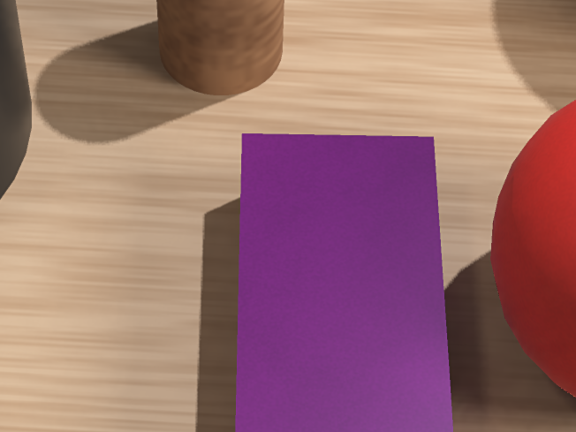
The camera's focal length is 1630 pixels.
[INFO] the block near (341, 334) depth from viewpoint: 32.6 cm.
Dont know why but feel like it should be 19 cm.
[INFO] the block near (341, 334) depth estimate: 32.6 cm.
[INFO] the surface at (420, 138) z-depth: 35.6 cm.
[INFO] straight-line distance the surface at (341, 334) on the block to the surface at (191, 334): 4.1 cm.
